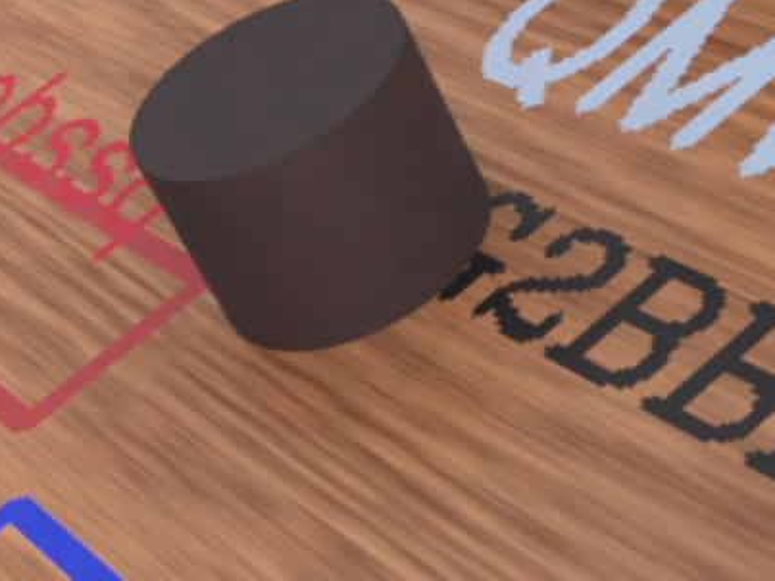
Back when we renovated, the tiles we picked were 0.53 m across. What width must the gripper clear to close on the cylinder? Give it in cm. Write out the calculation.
Depth ≈ 28.4 cm
Edge pixels: (182, 239), (447, 106)
Apparent size = √((447 − 182)² + (239 − 106)²) = 297 px
Focal length ≈ 2430 px
True size = depth × apparent size ÷ focal length = 28.4 × 297 ÷ 2430 = 3.5 cm
